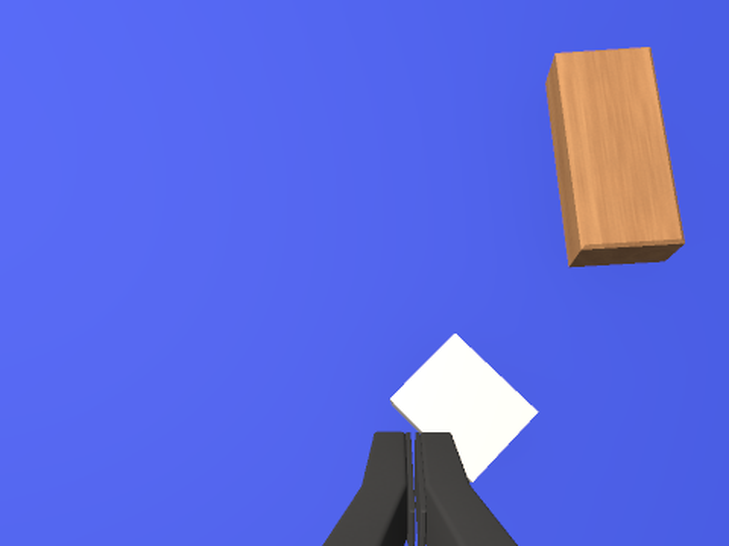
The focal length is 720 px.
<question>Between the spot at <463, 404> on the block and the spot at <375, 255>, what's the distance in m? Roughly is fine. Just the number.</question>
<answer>0.07</answer>
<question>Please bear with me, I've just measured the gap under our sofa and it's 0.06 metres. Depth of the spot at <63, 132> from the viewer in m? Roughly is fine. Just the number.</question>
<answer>0.29</answer>
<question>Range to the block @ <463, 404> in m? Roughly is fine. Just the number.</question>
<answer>0.23</answer>
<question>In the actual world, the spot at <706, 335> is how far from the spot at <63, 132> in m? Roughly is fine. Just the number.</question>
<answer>0.25</answer>
